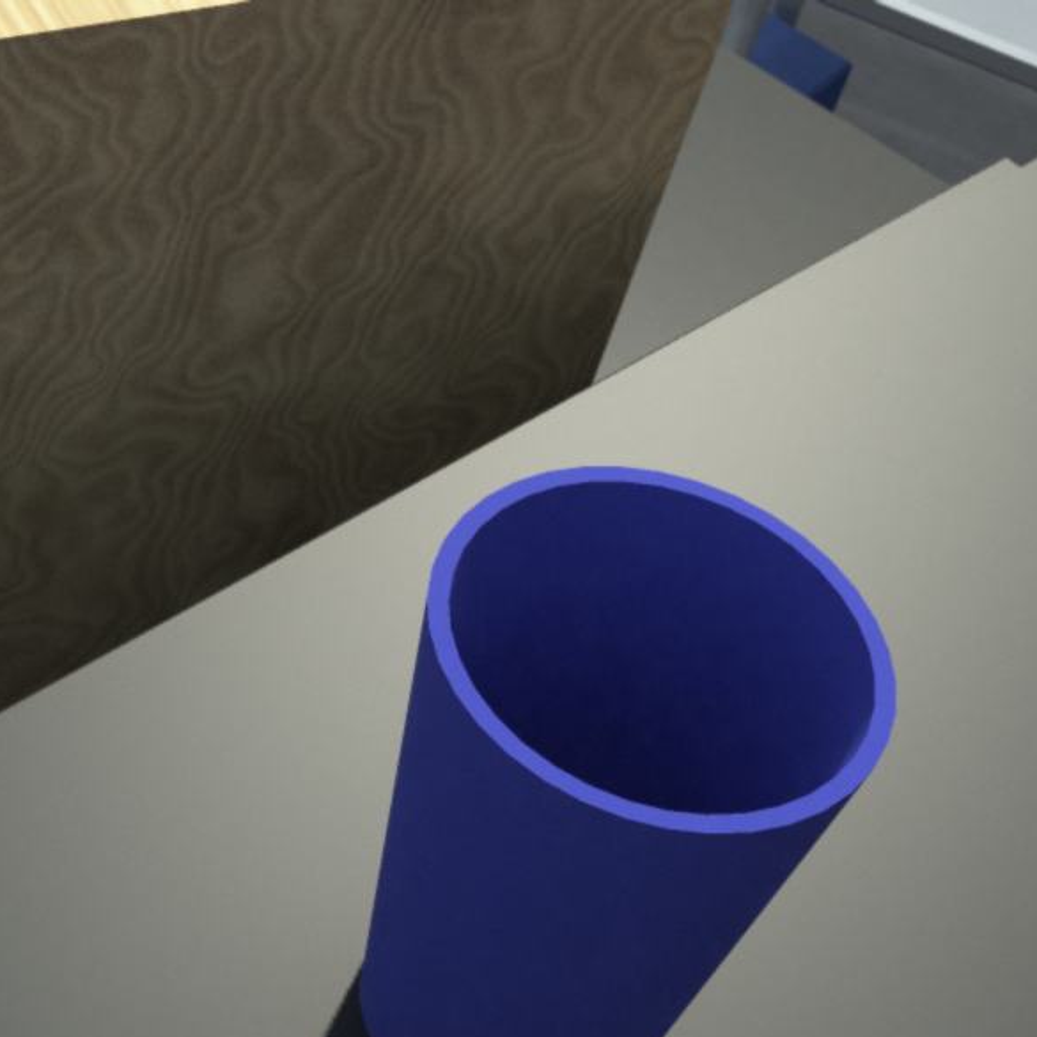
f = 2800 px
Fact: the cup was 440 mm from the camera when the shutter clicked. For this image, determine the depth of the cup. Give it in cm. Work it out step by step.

Depth = 44.0 cm (given)
So the depth is 44.0 cm.
